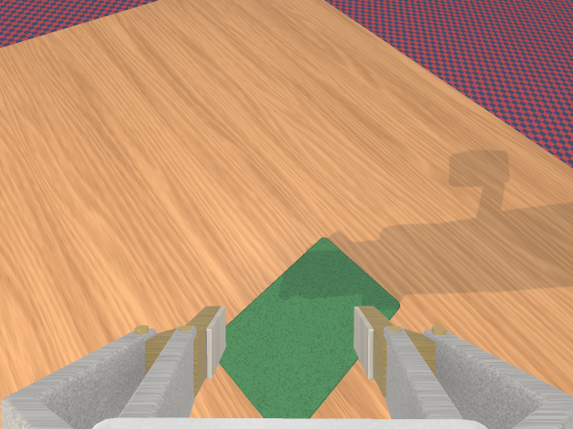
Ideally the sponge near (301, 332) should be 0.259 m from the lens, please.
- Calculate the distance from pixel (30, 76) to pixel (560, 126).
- Approximately 1.813 m.
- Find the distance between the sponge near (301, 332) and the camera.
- Approximately 0.204 m.
